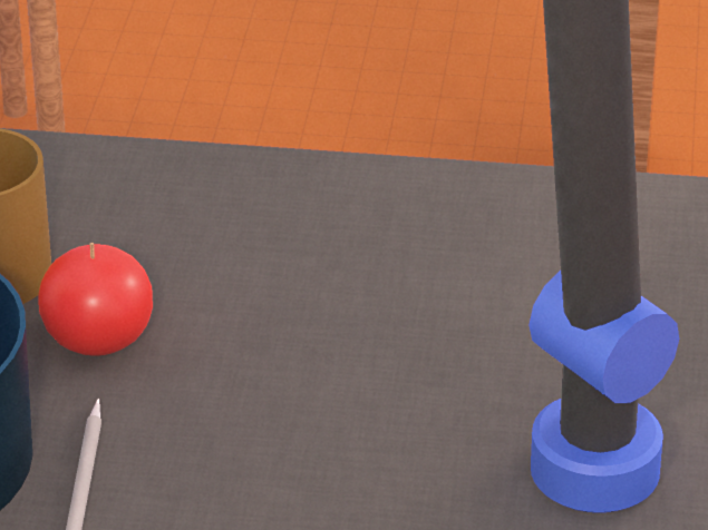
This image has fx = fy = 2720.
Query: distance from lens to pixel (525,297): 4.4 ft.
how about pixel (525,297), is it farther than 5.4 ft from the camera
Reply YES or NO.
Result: NO
